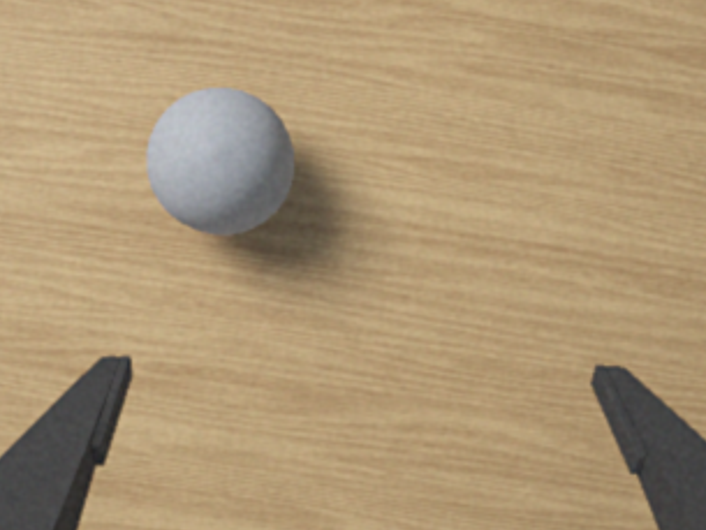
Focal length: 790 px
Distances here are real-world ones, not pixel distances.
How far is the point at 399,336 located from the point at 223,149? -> around 11.9 centimetres
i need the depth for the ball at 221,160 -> around 28.6 centimetres
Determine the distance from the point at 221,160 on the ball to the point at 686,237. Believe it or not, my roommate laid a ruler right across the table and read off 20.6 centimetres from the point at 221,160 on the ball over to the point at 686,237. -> 20.6 centimetres
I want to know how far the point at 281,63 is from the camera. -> around 33.5 centimetres
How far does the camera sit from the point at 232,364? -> around 33.4 centimetres
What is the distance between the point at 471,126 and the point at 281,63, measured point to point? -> around 8.7 centimetres
